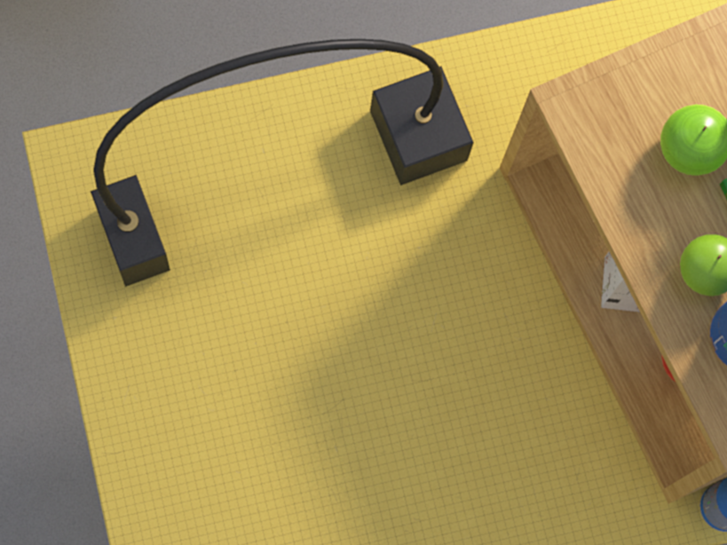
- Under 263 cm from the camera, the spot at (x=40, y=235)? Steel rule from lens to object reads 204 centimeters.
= Yes
